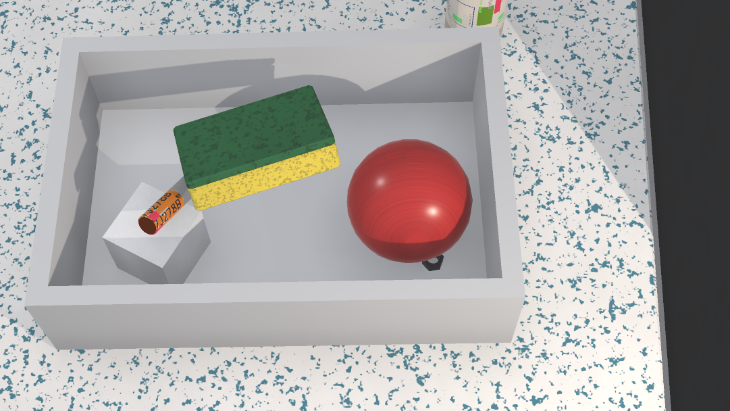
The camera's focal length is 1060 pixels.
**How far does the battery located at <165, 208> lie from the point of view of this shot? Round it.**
26 in

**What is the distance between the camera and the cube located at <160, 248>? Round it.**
27 in

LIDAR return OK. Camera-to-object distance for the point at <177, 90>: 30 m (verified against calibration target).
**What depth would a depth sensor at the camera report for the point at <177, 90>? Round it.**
It looks closer to 30 in, so I'd double-check that 30 m.

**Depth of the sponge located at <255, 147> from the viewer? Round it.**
26 in

